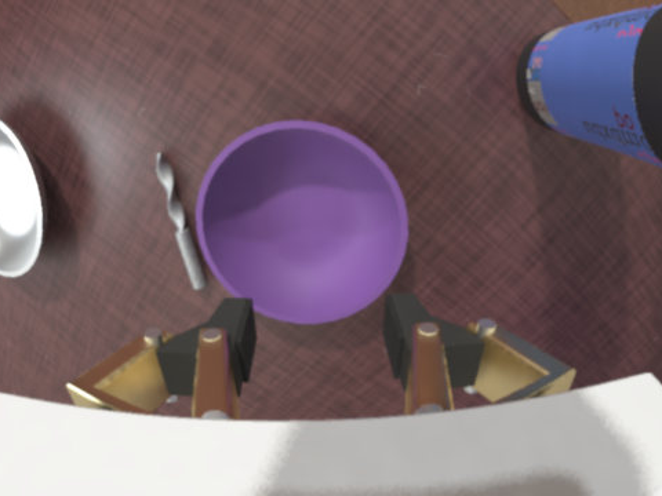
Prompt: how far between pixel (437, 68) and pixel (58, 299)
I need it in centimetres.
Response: Just about 27.2 centimetres.

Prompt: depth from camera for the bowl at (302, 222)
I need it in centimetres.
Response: It's about 18.9 centimetres away.

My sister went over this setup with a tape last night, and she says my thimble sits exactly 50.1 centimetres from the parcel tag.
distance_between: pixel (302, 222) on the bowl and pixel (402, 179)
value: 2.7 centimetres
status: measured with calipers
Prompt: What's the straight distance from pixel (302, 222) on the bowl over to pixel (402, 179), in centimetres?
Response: I get 2.7 centimetres.

